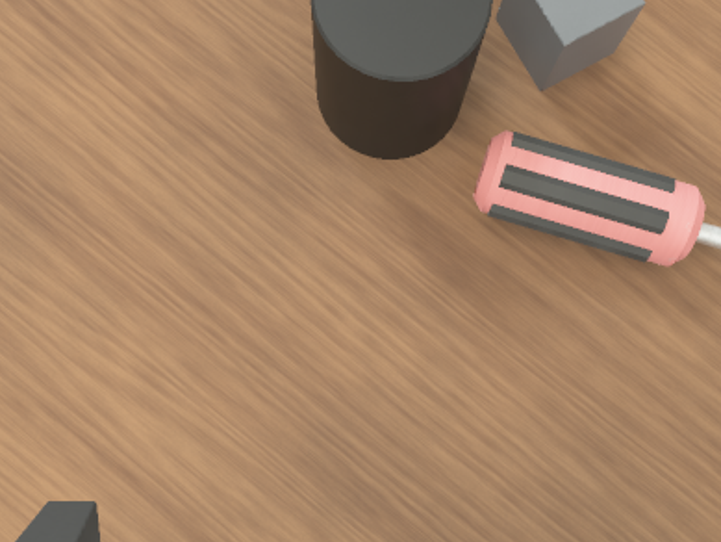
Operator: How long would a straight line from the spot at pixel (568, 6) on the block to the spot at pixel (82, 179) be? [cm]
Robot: My estimate is 14.4 cm.
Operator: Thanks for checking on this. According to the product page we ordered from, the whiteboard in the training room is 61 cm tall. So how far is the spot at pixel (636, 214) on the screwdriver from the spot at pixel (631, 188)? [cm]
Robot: They're about 0.7 cm apart.
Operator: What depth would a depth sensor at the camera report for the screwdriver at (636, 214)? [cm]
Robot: Depth: 24.6 cm.
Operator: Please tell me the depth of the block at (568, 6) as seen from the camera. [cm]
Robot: The camera is 25.2 cm from the block at (568, 6).
